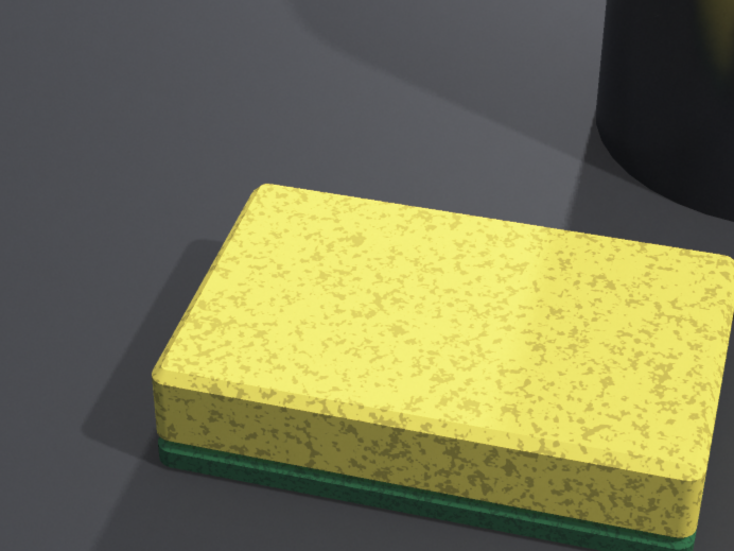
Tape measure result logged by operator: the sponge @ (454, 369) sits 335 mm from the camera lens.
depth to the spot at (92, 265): 400 mm
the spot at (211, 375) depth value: 334 mm
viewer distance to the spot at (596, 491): 322 mm
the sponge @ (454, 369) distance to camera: 335 mm
